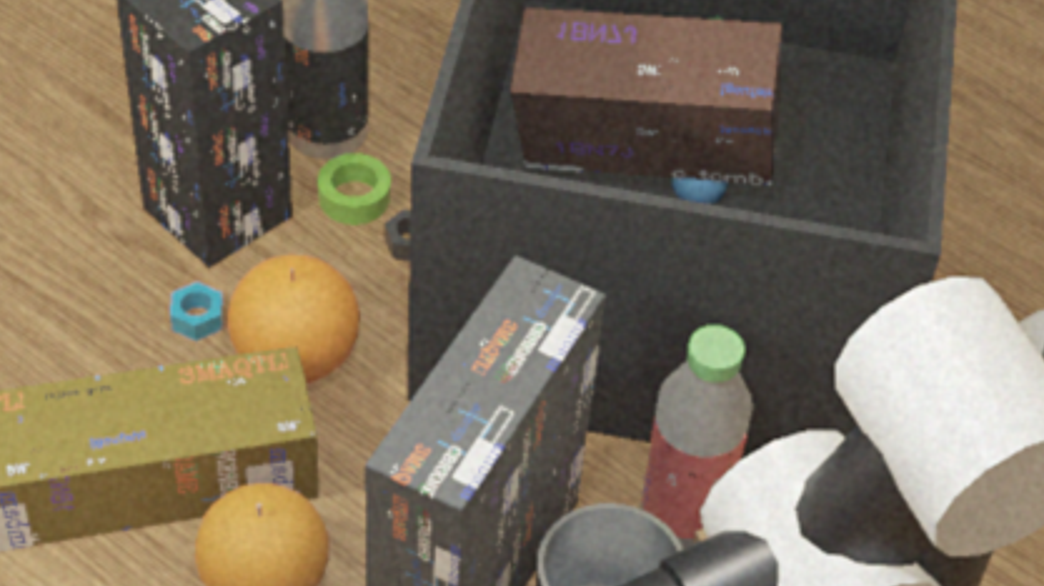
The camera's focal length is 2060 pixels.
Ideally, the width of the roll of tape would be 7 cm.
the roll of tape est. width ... 5 cm
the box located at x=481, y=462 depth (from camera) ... 104 cm
